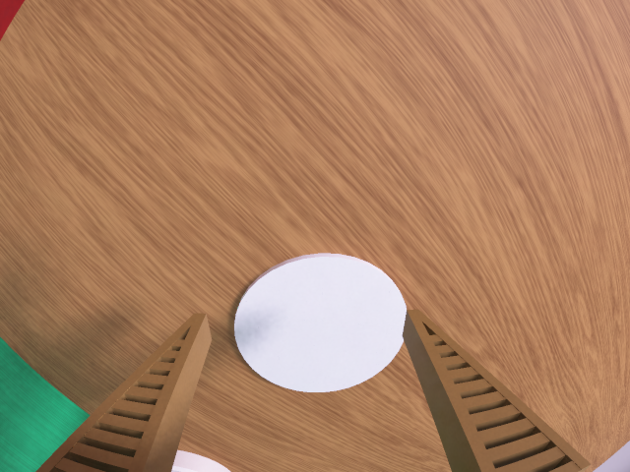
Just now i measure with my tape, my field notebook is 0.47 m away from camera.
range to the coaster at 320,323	0.168 m
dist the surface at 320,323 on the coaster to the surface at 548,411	0.286 m
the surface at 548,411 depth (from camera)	0.241 m
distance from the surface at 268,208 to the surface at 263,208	0.002 m
